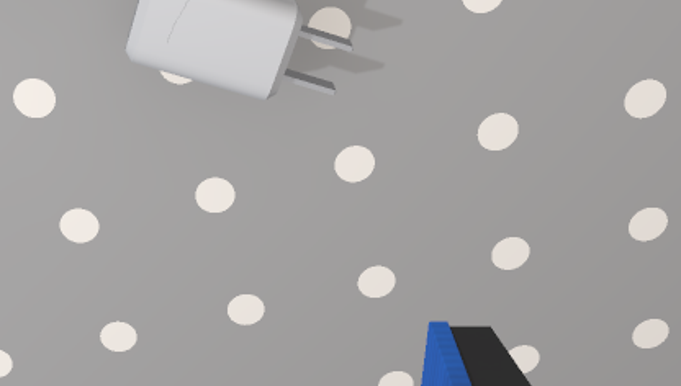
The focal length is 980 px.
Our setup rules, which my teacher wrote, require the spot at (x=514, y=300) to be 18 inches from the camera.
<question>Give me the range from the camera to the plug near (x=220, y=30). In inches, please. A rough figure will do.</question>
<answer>10</answer>
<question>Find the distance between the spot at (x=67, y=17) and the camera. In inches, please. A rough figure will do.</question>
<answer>10</answer>
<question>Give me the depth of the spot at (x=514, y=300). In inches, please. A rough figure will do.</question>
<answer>13</answer>
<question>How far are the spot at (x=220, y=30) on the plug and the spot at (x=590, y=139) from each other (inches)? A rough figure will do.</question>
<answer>5</answer>
